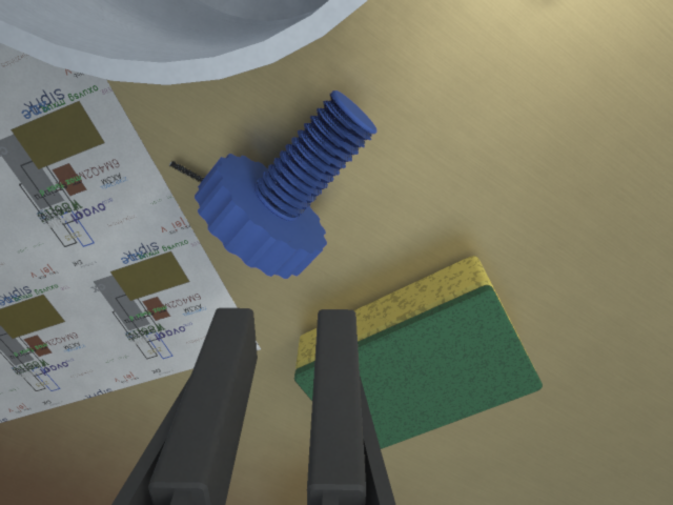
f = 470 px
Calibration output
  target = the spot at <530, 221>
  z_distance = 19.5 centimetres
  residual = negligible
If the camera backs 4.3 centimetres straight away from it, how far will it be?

23.8 centimetres

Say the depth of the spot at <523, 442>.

26 centimetres

